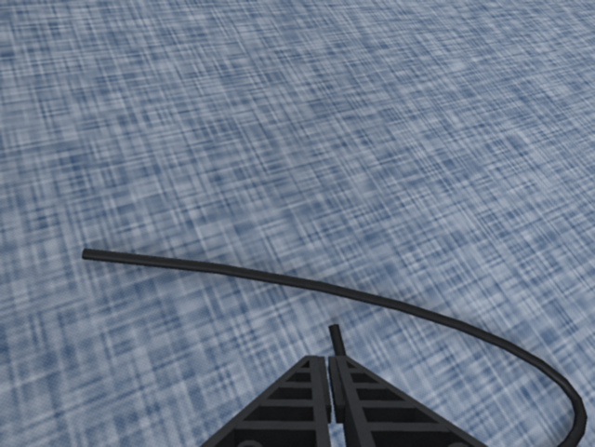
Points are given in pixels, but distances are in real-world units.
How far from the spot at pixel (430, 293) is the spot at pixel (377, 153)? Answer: About 9.9 centimetres.
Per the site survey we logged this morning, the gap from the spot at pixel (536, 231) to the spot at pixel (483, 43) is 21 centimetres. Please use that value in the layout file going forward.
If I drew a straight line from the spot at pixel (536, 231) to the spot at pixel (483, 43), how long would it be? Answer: 21 centimetres.
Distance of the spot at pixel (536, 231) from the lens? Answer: About 28 centimetres.
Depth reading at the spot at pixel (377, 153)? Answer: About 28.3 centimetres.
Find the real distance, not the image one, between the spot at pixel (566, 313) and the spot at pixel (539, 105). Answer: About 19.8 centimetres.
